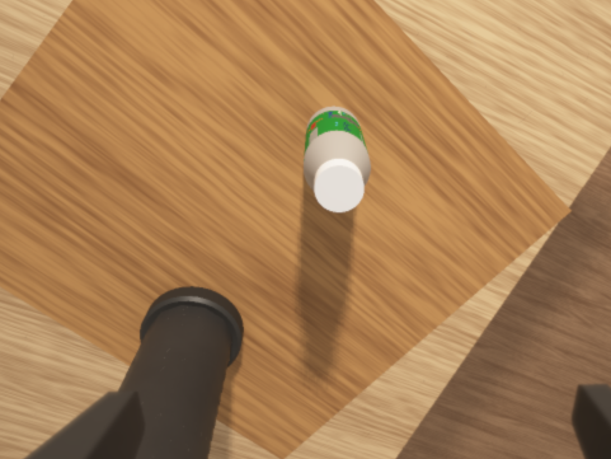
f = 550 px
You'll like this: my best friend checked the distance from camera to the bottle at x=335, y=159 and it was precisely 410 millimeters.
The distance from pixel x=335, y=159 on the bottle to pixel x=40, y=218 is 344 millimeters.
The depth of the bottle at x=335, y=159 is 410 millimeters.
